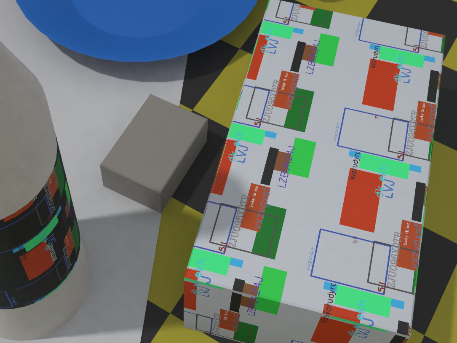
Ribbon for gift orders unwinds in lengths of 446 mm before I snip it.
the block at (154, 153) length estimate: 56 mm
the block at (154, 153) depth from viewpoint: 383 mm
